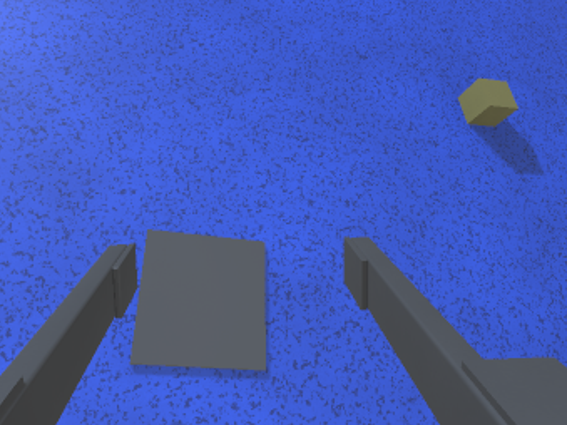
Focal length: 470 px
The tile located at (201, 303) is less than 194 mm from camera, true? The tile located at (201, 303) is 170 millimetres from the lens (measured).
Yes.
